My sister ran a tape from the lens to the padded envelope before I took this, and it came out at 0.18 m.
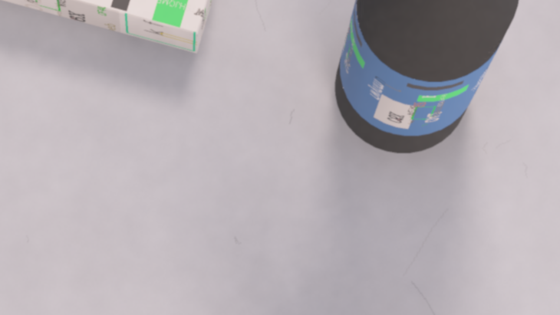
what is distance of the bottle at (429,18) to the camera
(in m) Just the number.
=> 1.003
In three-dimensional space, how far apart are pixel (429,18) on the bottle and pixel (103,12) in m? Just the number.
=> 0.248
